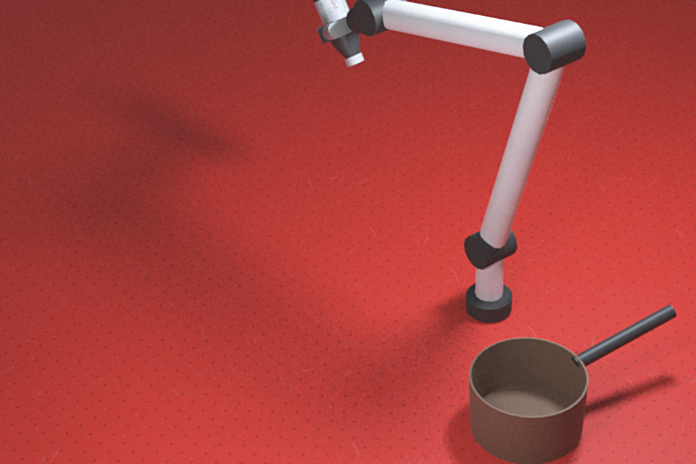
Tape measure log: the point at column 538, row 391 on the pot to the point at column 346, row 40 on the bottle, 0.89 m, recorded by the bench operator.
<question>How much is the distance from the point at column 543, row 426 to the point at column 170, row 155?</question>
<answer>Straight line: 1.42 m.</answer>
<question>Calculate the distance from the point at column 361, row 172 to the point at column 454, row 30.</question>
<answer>I get 0.91 m.</answer>
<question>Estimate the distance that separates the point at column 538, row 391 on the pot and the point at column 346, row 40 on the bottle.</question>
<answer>0.89 m</answer>
